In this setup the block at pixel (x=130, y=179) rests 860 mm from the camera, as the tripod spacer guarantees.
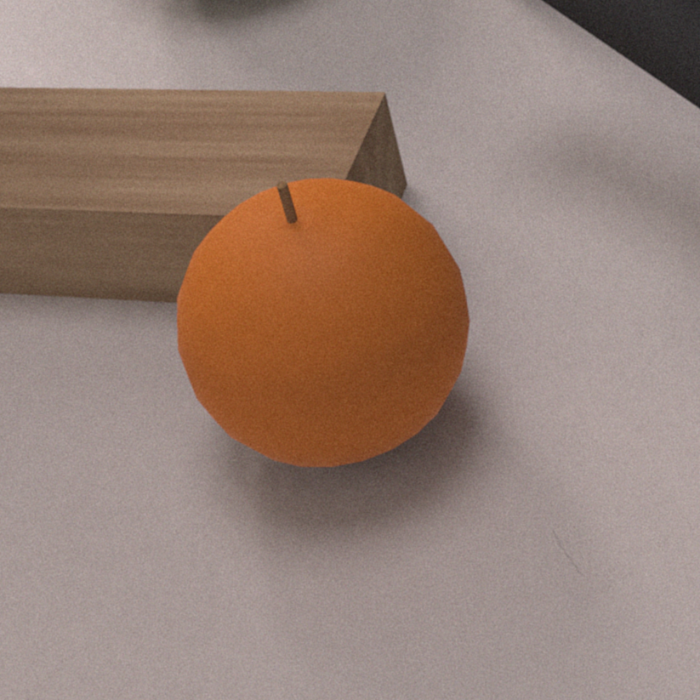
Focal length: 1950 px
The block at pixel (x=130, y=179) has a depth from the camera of 860 mm.
